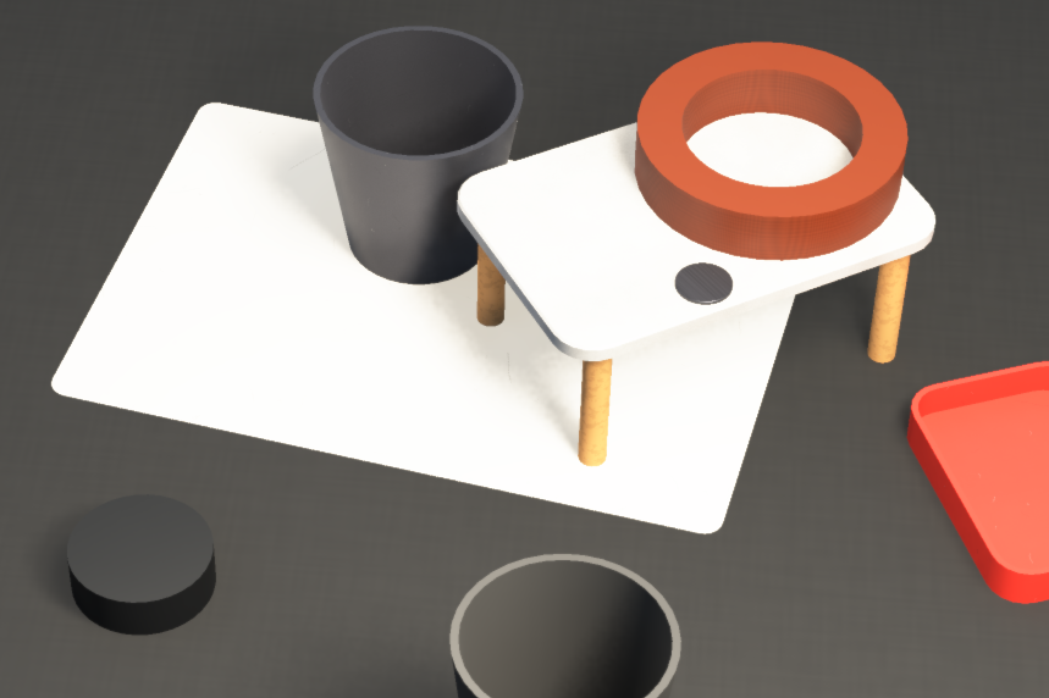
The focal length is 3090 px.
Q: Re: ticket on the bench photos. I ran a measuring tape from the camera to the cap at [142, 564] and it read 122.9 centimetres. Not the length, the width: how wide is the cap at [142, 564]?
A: 5.7 centimetres
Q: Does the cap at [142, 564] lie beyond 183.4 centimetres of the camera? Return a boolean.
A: False
